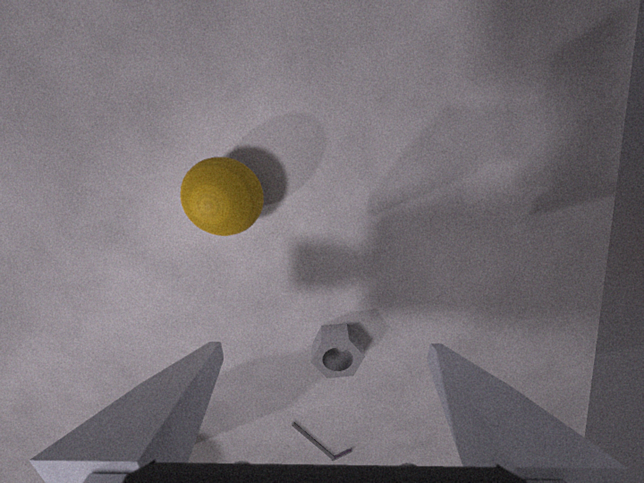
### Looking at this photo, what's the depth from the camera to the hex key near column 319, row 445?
22.8 centimeters

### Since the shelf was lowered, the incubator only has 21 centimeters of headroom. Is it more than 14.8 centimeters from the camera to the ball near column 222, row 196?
no

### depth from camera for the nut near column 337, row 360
18.7 centimeters

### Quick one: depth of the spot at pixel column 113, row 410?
7.4 centimeters

